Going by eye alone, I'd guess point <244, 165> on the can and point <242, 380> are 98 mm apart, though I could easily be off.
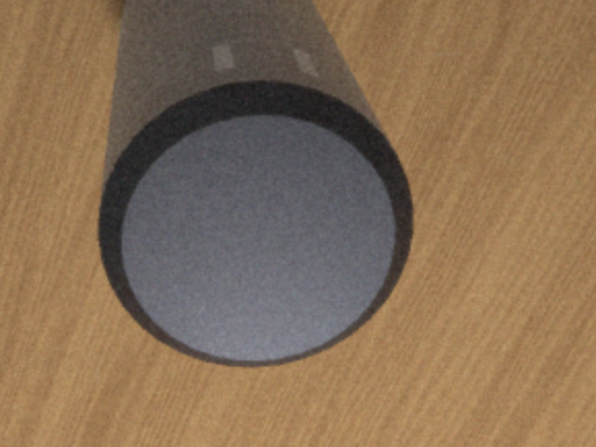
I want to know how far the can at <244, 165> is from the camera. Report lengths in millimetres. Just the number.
168
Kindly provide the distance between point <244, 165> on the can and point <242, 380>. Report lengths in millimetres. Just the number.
187
